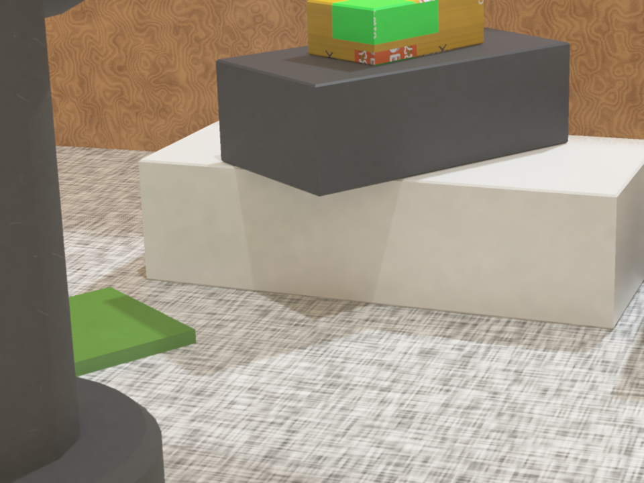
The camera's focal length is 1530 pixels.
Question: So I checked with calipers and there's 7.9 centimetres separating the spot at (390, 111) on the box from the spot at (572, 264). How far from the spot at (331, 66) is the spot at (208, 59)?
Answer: 22.9 centimetres

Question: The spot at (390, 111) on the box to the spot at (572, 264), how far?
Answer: 7.9 centimetres

